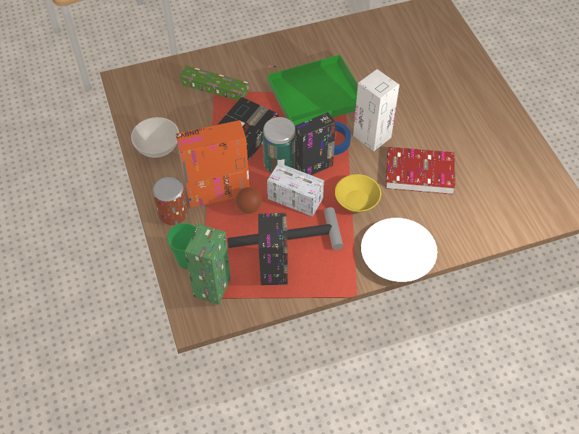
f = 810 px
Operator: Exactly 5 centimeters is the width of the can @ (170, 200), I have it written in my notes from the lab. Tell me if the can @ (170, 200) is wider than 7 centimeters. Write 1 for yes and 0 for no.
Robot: 0
